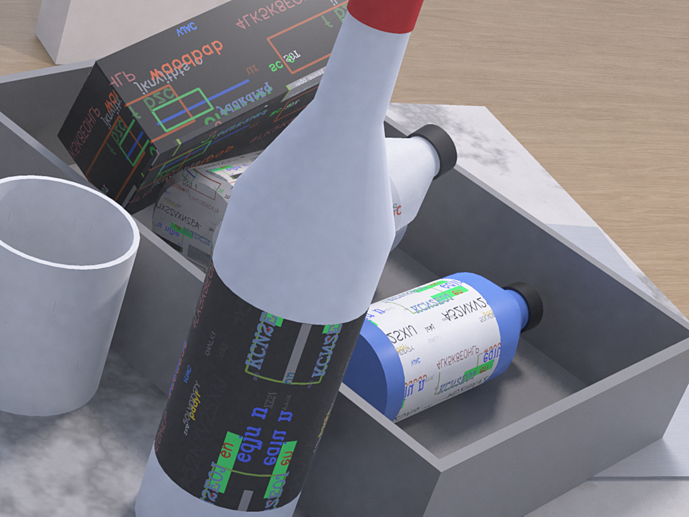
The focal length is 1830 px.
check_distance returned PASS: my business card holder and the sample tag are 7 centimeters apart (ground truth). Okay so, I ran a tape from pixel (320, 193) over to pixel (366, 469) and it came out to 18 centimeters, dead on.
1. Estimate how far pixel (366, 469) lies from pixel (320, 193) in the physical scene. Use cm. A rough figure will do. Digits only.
18
